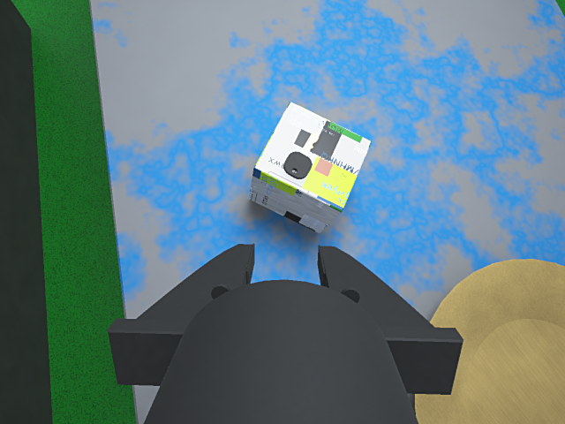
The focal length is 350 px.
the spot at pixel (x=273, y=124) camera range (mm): 348
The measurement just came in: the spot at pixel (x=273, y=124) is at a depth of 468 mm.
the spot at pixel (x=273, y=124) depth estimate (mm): 468
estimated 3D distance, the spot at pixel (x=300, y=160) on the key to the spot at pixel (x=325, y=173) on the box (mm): 29
